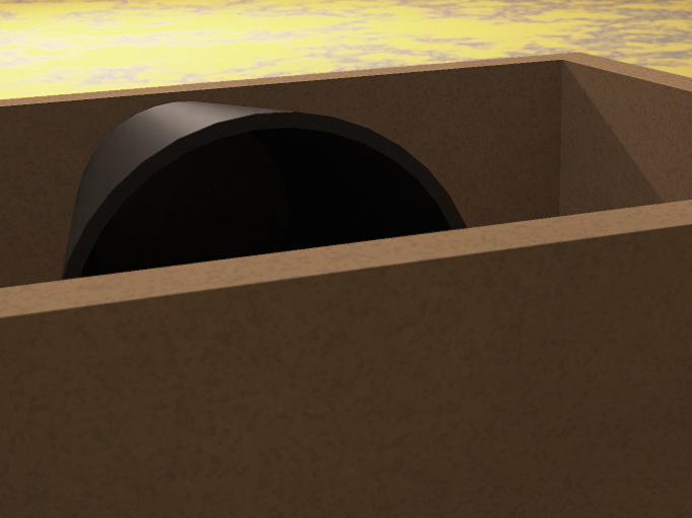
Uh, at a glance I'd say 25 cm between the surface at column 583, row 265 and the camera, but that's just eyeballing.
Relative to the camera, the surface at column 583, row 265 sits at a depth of 18.8 cm.
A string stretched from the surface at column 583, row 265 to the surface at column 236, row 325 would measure 5.8 cm.
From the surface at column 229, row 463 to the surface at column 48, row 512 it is 2.8 cm.
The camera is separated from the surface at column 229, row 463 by 17.8 cm.
